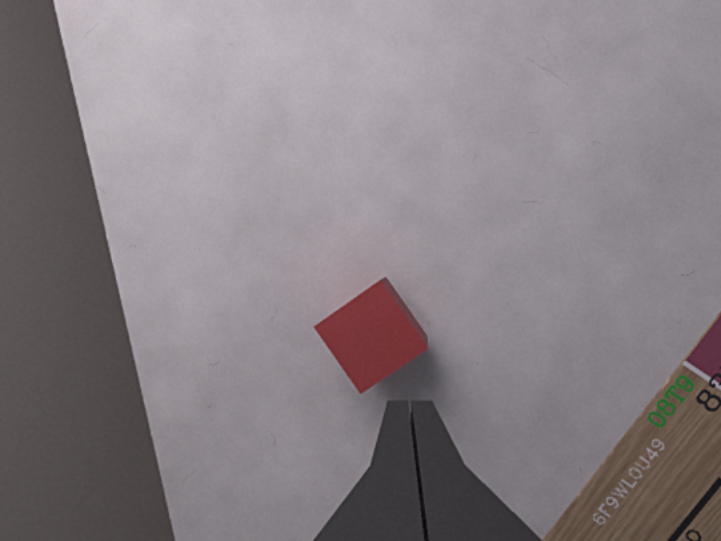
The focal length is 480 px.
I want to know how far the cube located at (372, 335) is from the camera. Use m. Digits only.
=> 0.24
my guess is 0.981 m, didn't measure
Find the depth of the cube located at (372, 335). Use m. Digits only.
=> 0.24
